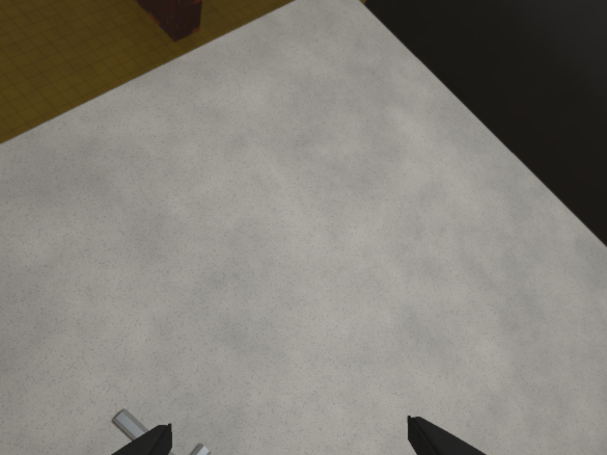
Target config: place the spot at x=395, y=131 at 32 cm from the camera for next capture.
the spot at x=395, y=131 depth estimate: 39.1 cm
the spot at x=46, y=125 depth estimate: 29.7 cm
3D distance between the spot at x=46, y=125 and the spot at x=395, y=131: 28.1 cm
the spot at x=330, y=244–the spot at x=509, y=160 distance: 22 cm
